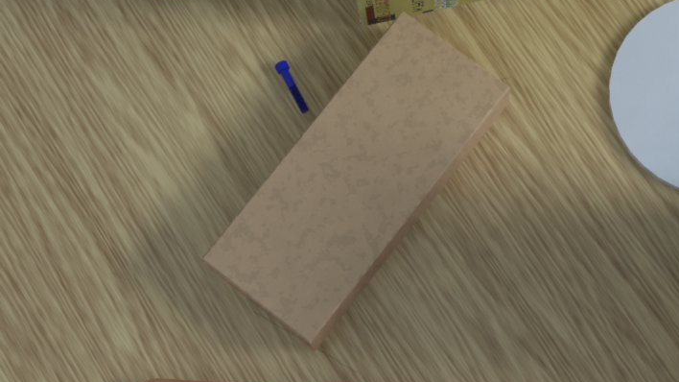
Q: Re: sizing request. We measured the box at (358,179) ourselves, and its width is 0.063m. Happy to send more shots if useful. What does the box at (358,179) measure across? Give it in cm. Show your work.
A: Physical span = 6.3 cm (given)
No estimate is needed, so the answer is 6.3 cm.
